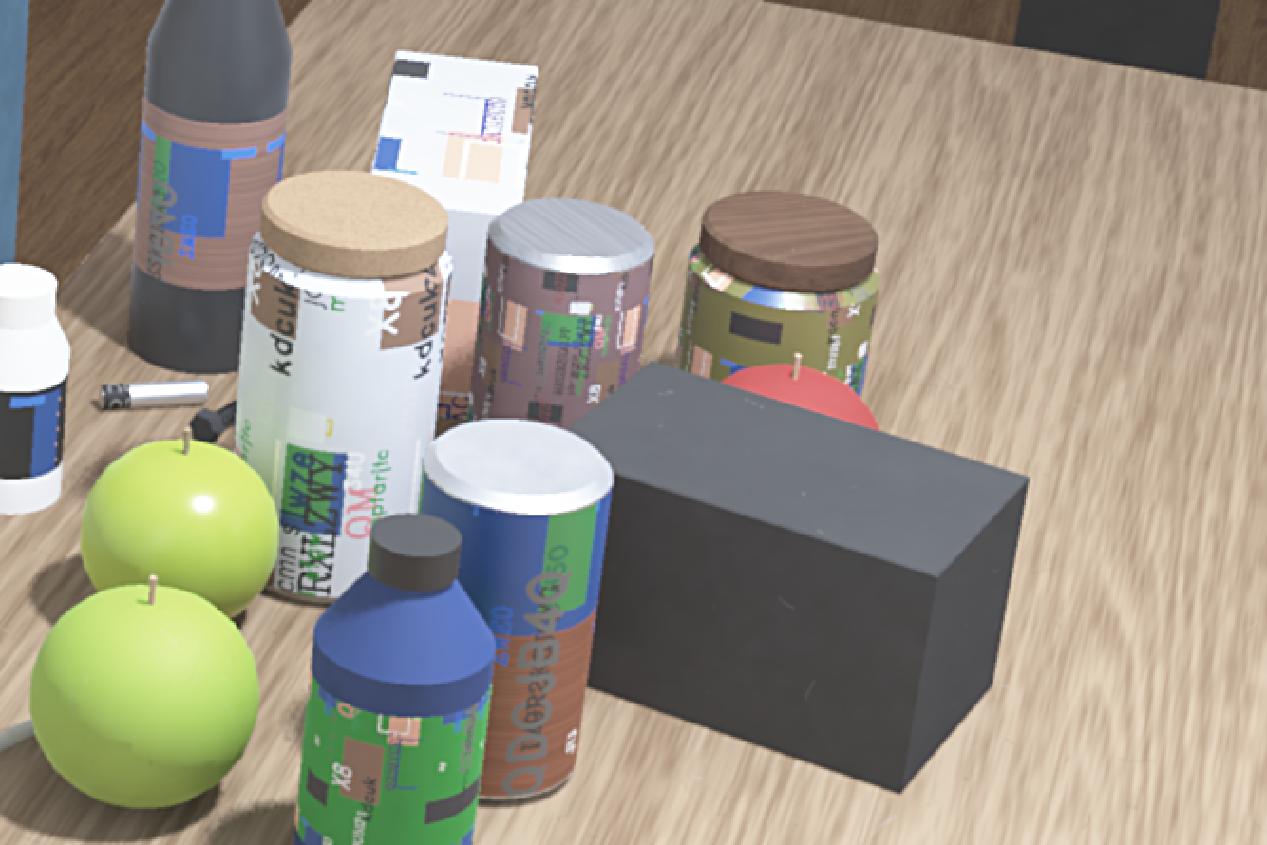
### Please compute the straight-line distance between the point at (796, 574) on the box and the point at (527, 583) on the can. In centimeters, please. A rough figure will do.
12

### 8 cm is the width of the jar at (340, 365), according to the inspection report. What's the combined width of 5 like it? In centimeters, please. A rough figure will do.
40

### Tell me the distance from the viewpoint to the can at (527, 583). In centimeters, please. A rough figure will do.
147

